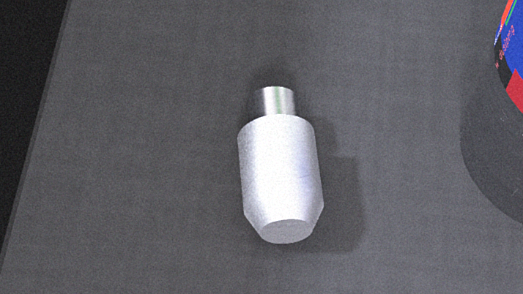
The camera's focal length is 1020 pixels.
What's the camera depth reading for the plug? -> around 266 mm
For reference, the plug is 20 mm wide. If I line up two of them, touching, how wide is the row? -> 40 mm
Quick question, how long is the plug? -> around 44 mm
